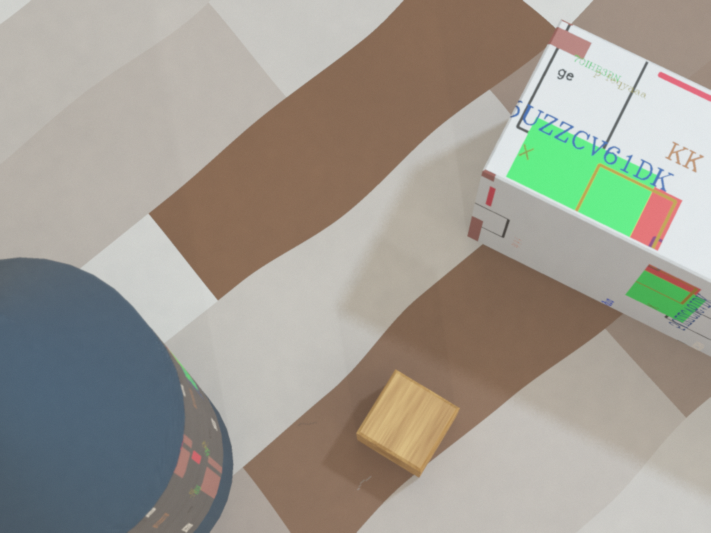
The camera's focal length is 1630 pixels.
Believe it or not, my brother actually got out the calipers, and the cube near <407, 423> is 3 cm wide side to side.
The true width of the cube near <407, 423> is 3 cm.
